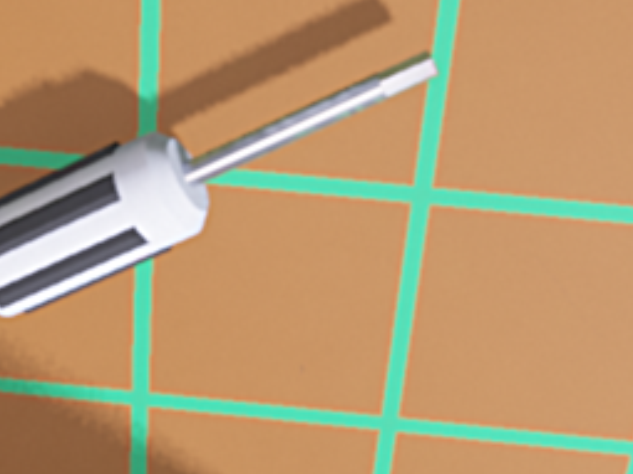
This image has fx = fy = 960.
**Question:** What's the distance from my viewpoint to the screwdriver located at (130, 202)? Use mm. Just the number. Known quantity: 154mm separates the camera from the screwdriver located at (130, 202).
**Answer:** 154

